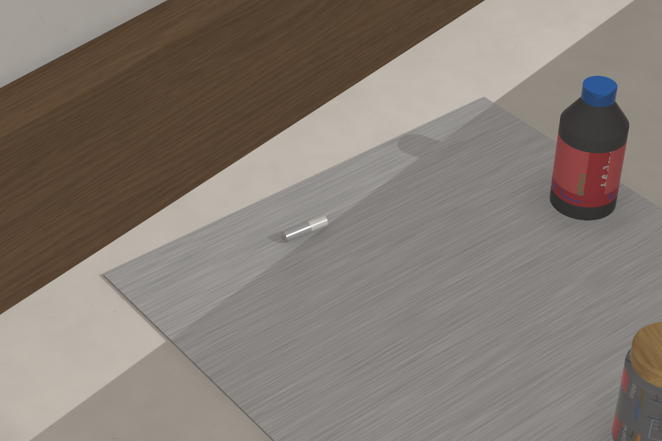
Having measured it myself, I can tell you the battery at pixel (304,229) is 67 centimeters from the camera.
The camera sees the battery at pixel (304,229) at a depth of 67 centimeters.
